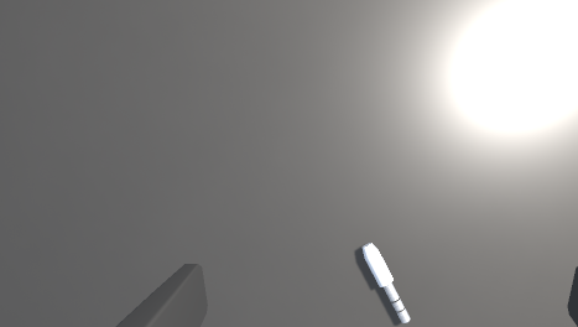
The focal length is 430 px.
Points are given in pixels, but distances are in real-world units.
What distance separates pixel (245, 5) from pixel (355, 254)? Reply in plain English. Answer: Measured in 3D, the distance from pixel (245, 5) to pixel (355, 254) is 0.169 m.
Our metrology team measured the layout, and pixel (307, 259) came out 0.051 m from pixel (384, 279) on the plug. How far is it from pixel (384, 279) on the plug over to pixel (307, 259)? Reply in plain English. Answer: Measured in 3D, the distance from pixel (384, 279) on the plug to pixel (307, 259) is 0.051 m.
